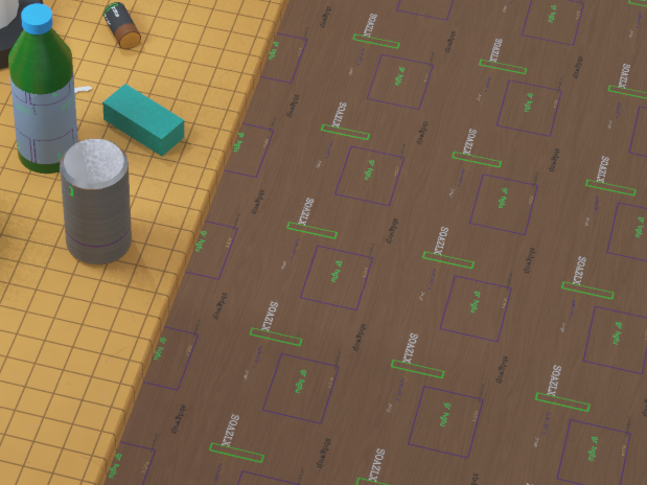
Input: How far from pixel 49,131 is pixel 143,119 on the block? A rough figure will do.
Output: The 3D distance between pixel 143,119 on the block and pixel 49,131 comes to 0.1 m.
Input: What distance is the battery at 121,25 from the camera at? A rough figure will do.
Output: Along the camera's viewing axis, the battery at 121,25 is 2.4 m out.
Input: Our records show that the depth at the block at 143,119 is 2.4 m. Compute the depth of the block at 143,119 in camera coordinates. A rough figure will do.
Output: Seen from the camera, the block at 143,119 lies at a depth of 2.4 m.
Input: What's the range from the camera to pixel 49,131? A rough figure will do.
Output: Pixel 49,131 is at a depth of 2.3 m.
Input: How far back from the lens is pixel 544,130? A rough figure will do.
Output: Pixel 544,130 sits 3.8 m from the camera.
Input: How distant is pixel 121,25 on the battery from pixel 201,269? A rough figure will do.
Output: The Euclidean distance from pixel 121,25 on the battery to pixel 201,269 measures 1.1 m.
